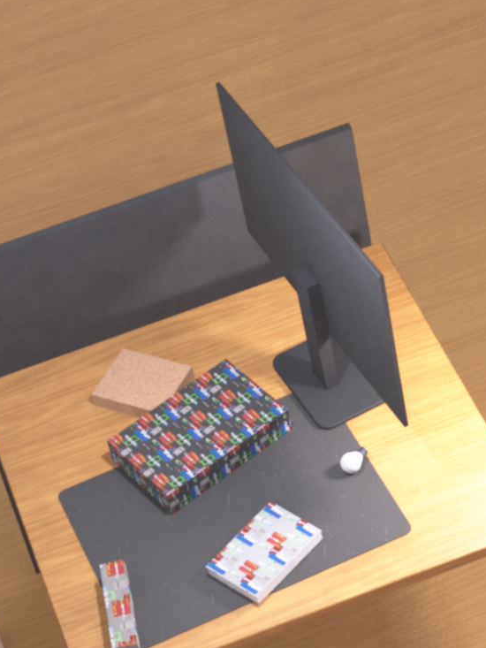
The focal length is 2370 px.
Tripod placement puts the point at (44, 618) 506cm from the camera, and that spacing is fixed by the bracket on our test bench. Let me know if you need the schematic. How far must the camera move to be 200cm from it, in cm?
306cm.

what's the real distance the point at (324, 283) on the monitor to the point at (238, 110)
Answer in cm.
About 34cm.

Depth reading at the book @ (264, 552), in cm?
About 413cm.

